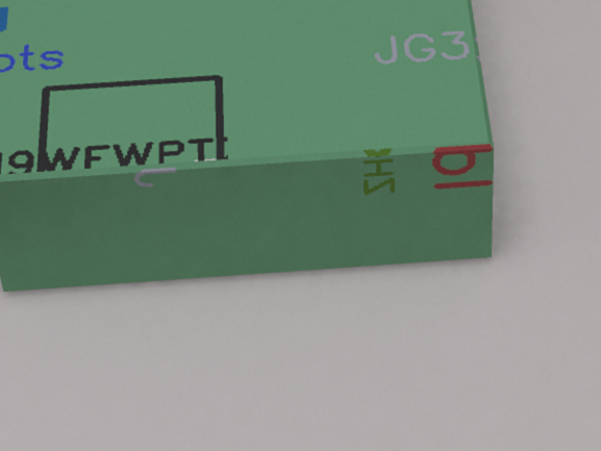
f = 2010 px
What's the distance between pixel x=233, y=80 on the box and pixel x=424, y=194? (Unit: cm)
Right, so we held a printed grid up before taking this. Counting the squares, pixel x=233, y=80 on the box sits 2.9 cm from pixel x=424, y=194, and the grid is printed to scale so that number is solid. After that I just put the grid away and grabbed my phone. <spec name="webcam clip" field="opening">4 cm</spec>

2.9 cm.

